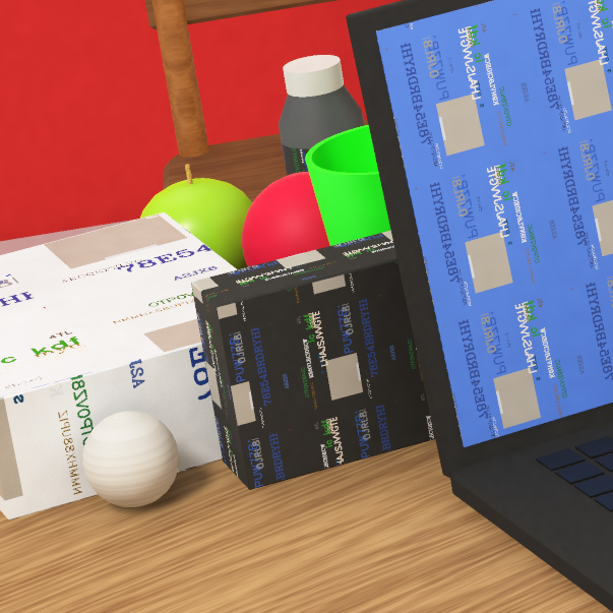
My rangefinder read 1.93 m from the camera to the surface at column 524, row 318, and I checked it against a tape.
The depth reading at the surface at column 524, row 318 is 1.93 m.
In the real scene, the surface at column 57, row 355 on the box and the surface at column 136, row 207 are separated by 3.67 m, point to point.
